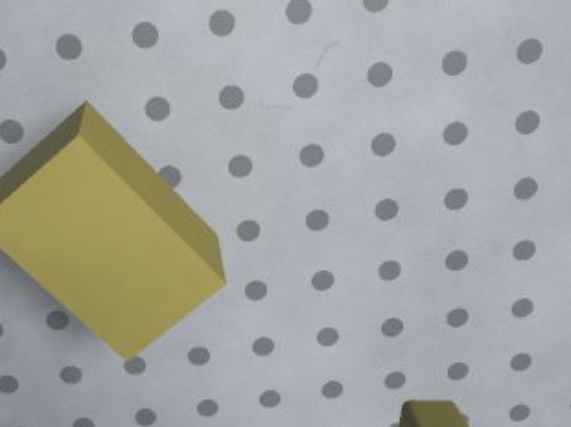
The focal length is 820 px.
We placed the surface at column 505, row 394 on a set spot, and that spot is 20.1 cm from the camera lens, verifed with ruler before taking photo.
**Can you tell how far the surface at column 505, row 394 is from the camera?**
20.1 cm.

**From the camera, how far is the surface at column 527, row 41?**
Approx. 16.6 cm.

